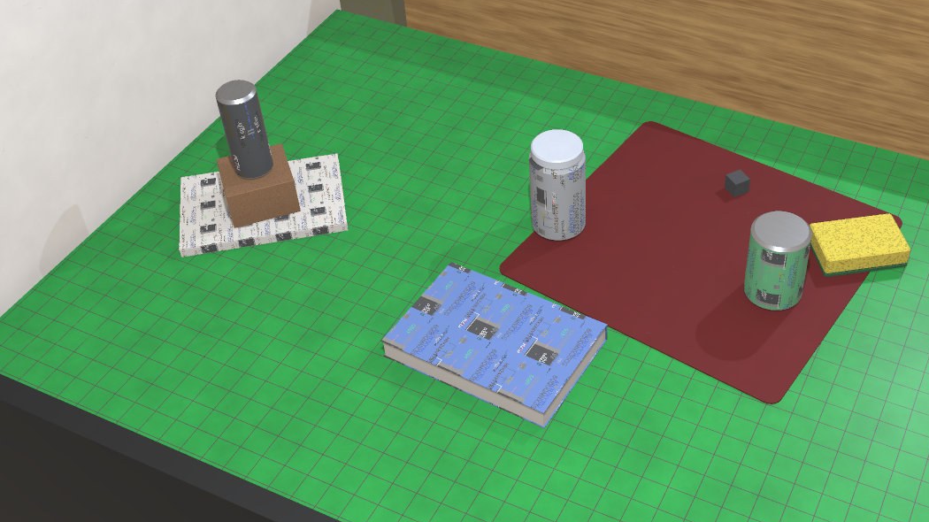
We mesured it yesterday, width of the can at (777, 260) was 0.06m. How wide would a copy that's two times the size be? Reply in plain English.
That would be 0.12m.
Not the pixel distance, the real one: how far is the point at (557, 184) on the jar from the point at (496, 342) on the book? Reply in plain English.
The segment joining the point at (557, 184) on the jar and the point at (496, 342) on the book has a length of 0.19m.
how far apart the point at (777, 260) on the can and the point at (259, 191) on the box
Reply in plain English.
The 3D distance between the point at (777, 260) on the can and the point at (259, 191) on the box comes to 0.58m.
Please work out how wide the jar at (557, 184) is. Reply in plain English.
The width across the jar at (557, 184) works out to 0.06m.
